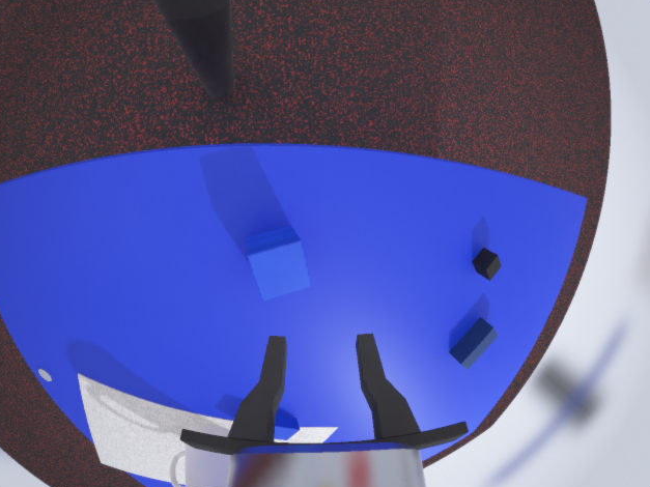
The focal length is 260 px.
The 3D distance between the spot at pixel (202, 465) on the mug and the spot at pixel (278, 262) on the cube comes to 28 centimetres.
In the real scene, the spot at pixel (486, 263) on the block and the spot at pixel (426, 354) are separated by 16 centimetres, point to point.
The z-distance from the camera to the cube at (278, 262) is 17 centimetres.
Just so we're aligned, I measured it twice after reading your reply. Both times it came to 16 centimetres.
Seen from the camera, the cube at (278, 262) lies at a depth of 16 centimetres.
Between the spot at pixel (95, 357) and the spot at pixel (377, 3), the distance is 110 centimetres.
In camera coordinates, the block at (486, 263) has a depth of 26 centimetres.
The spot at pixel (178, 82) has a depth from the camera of 53 centimetres.
